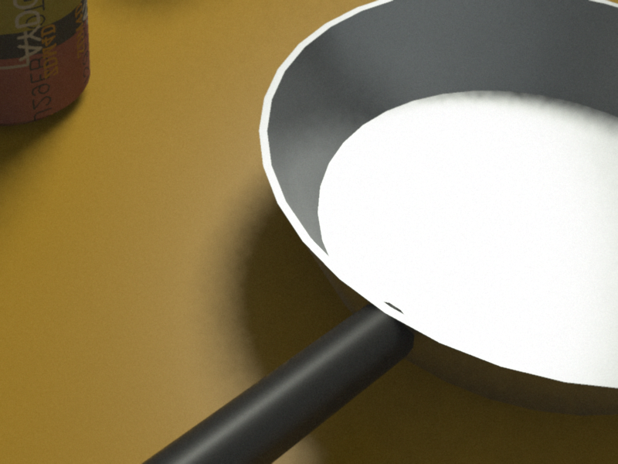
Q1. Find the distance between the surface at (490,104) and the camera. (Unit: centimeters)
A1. Approximately 54.4 cm

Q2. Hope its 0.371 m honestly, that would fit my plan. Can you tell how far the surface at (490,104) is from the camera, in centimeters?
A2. Approximately 54.4 cm

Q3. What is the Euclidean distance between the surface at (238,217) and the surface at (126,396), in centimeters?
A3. Approximately 10.2 cm

